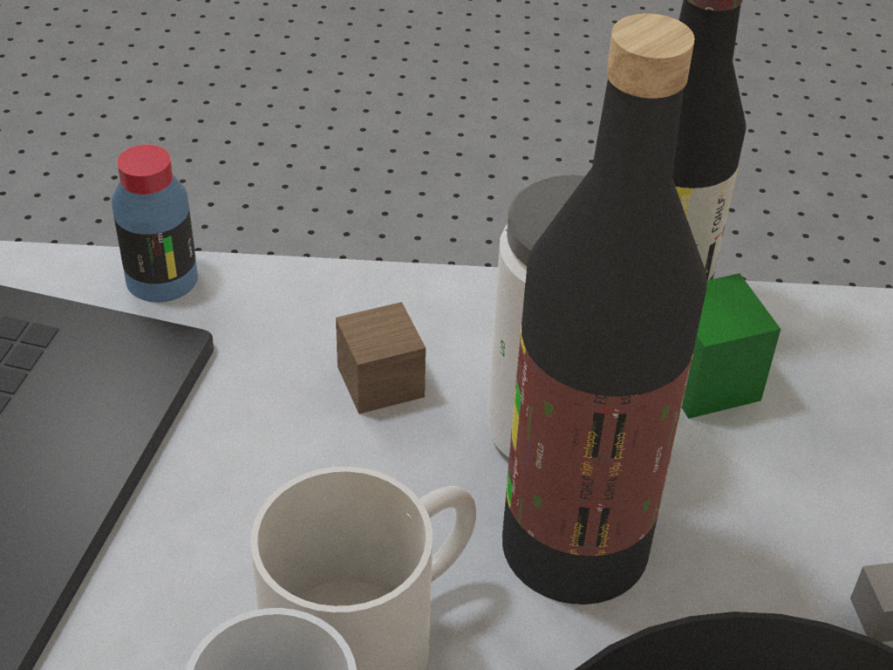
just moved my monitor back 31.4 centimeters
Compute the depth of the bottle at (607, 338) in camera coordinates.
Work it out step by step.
Physical span: about 7.4 cm
Edges: (525, 290), (698, 327)
Span in the image = sqrt((698 - 525)^2 + (327 - 290)^2) = 177 px
Focal length: about 1380 px
Distance = focal length * physical span / span in the image = 1380 * 7.4 / 177 = 57.7 cm
